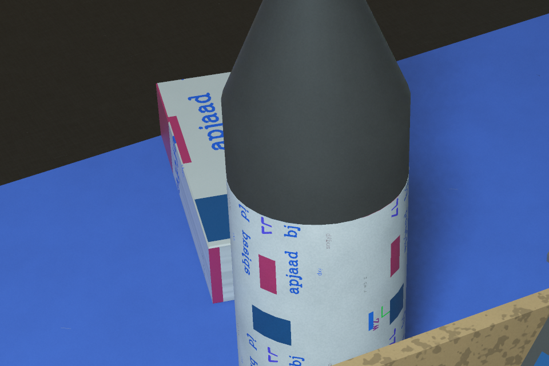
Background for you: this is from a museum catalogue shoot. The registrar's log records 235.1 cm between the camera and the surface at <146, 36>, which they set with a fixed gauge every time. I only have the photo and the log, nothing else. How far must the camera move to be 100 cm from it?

Going by the figure you gave, it's 135.1 cm.

